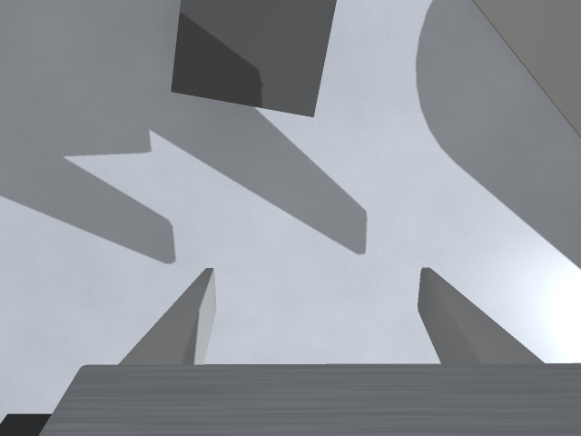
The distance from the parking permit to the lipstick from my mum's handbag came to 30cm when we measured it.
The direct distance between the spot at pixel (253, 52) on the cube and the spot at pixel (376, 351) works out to 12.4cm.
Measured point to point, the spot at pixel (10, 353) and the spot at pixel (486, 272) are 17.7cm apart.
